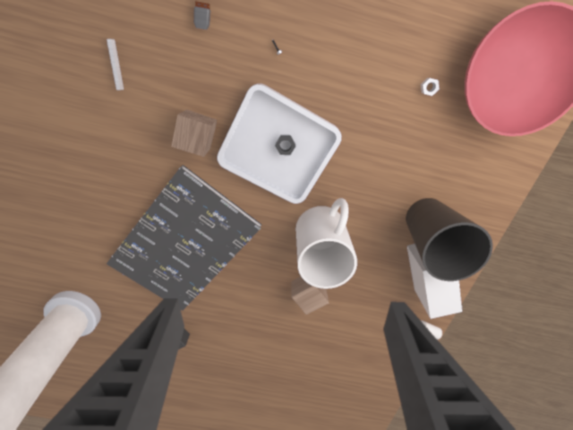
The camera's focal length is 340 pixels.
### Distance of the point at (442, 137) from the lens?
approximately 48.9 cm

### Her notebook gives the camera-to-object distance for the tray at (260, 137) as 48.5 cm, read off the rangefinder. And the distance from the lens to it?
48.5 cm

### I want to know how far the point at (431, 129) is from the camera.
approximately 48.3 cm

